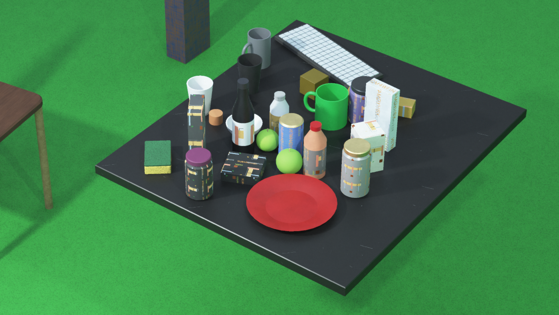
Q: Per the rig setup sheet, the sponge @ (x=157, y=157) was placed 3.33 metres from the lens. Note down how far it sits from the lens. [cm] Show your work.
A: Distance from the camera ≈ 333.0 cm (from the question)
No estimate is needed, so the answer is 333.0 cm.
